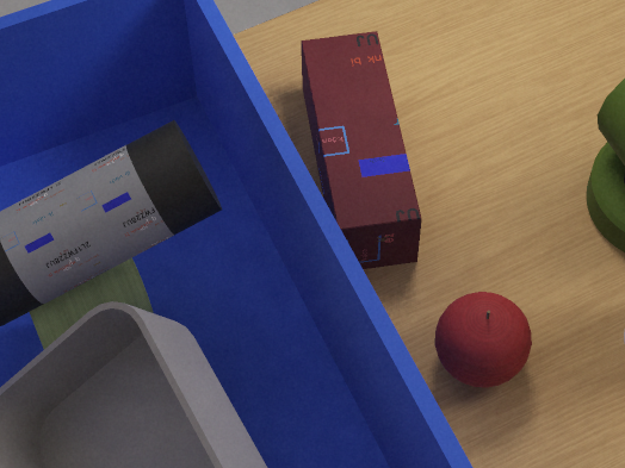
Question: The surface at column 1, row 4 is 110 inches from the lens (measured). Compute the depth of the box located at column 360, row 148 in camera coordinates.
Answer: ~55.6 inches

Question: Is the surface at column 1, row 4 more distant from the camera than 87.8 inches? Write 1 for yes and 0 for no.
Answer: 1

